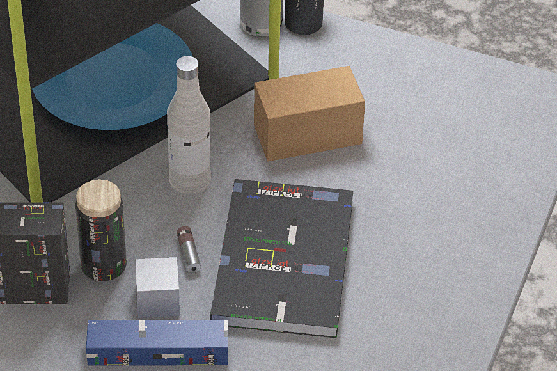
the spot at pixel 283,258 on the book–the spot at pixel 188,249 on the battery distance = 0.4 ft
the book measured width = 0.6 ft
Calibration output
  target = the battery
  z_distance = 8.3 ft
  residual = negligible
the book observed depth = 8.3 ft
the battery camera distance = 8.3 ft
